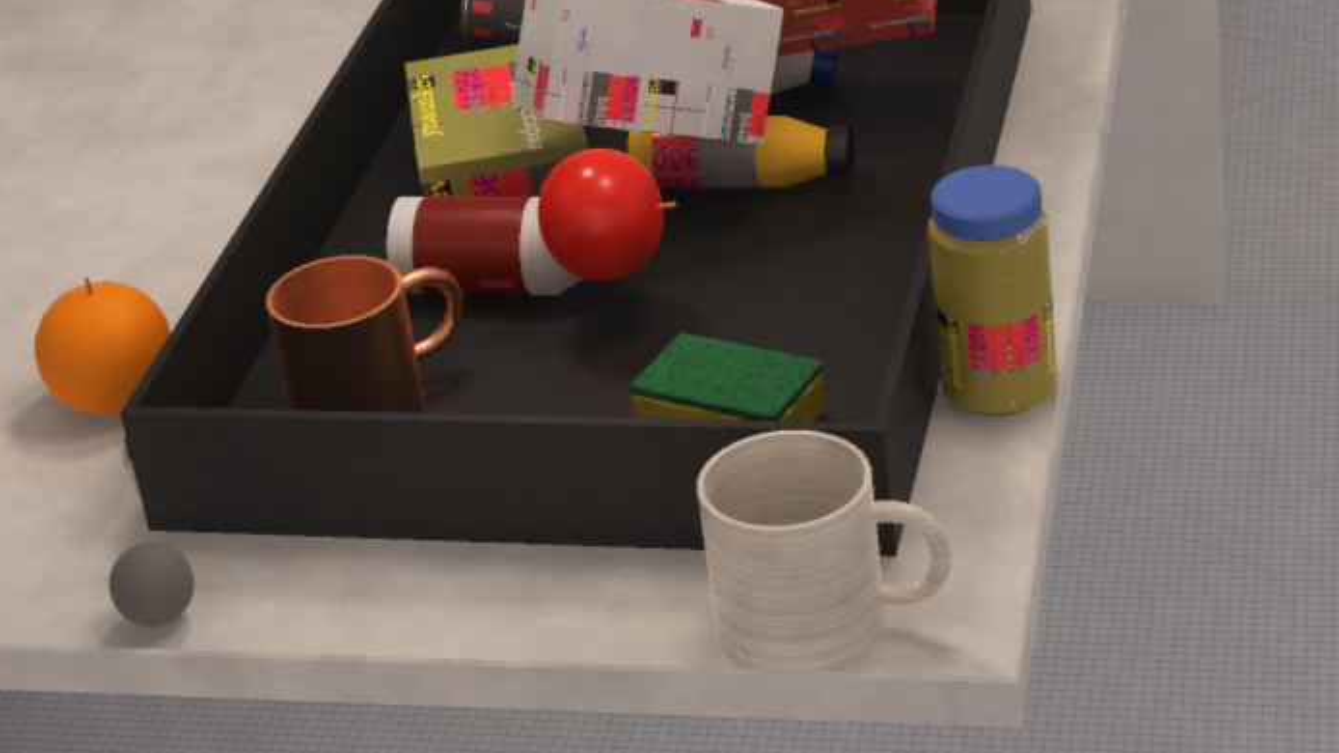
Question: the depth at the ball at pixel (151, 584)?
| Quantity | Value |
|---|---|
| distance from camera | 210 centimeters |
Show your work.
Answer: Distance ≈ 210.0 cm (your figure)
Answer: 210.0 cm
